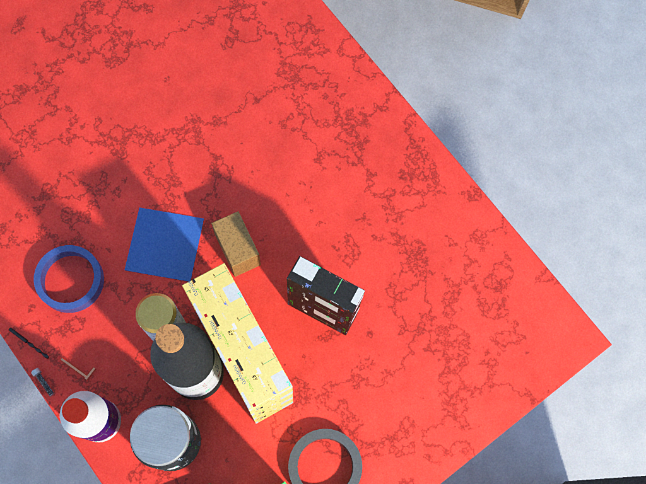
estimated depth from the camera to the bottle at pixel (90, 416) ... 1.158 metres
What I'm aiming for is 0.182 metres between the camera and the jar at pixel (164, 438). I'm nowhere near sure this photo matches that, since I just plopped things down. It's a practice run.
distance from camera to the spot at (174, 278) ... 1.343 metres
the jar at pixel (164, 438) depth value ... 1.16 metres
